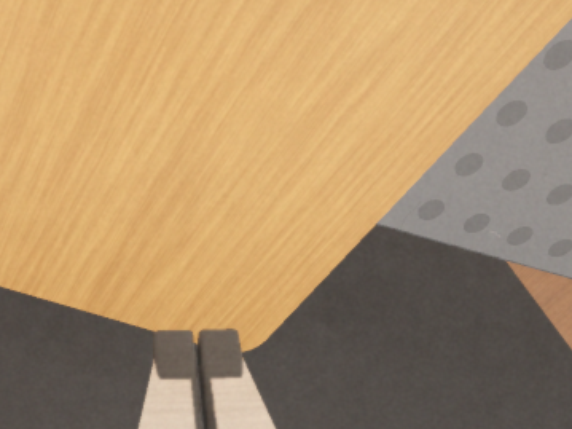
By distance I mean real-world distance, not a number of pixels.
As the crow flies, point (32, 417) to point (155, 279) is 19.8 cm.
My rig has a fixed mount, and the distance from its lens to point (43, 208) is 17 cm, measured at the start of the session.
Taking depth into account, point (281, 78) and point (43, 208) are 8.2 cm apart.
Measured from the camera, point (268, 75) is 16.1 cm away.
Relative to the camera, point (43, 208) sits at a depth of 17 cm.
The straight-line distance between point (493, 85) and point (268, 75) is 6.5 cm.
